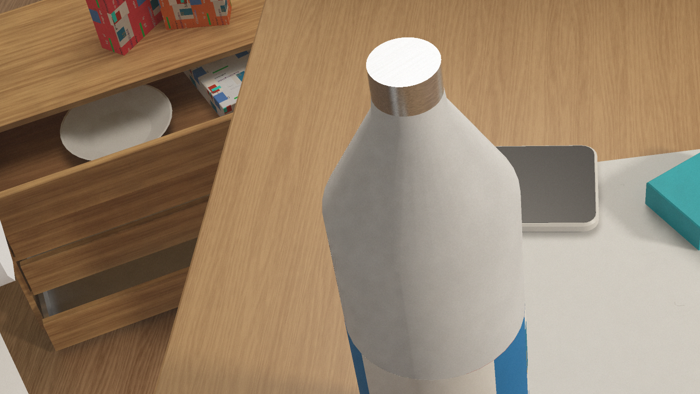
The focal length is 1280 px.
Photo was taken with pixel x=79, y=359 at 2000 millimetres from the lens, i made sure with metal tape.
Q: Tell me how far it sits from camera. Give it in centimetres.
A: 200 cm
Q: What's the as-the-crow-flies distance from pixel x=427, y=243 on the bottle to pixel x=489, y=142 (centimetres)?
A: ~5.9 cm
